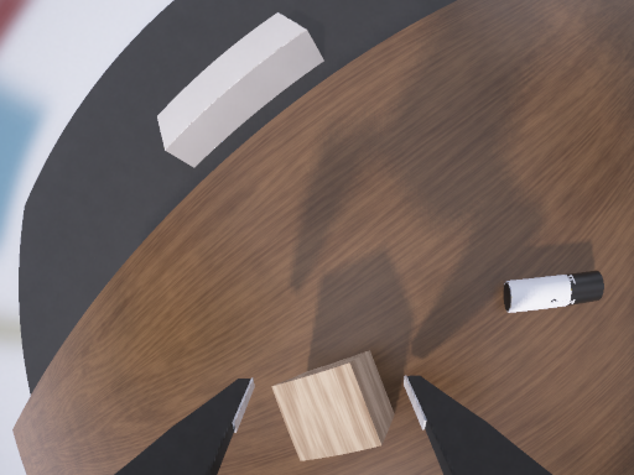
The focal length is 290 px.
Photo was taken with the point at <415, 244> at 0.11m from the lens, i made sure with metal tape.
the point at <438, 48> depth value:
0.13m
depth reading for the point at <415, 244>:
0.11m
